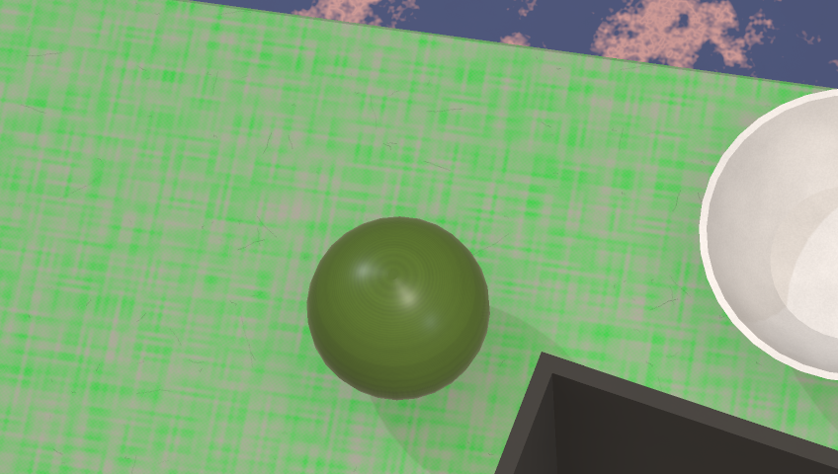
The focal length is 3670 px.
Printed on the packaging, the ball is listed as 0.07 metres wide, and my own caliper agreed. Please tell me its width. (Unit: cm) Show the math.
True size ≈ 7.0 cm (as stated)
There's nothing to calculate: the width is 7.0 cm.
